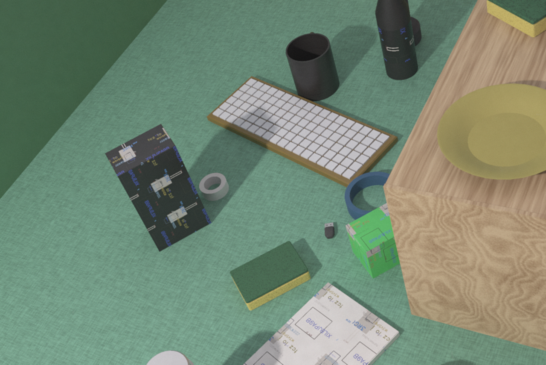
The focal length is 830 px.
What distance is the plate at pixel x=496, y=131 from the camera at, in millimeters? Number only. 1007
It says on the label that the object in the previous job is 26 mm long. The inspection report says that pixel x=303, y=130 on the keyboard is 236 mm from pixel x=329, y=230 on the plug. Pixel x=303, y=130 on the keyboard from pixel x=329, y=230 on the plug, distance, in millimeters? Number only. 236
